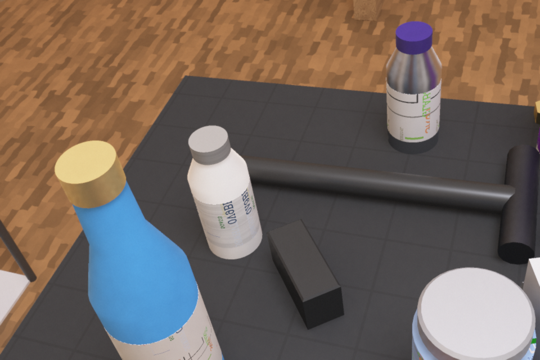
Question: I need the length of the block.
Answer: 3.2 inches

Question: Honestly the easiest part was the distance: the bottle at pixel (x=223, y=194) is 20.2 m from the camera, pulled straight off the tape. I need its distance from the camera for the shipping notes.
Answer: That 20.2 m doesn't fit this picture. I'd estimate 20.2 inches.

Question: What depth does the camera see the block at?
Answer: 19.6 inches

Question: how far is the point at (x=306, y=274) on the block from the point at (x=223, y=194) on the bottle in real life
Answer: 3.4 inches

